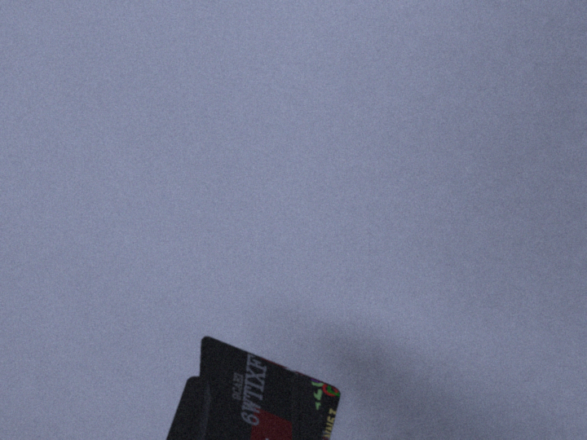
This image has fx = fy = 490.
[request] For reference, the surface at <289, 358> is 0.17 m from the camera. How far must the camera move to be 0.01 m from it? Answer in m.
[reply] That comes to 0.16 m.
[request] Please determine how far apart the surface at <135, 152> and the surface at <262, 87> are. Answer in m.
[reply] 0.052 m
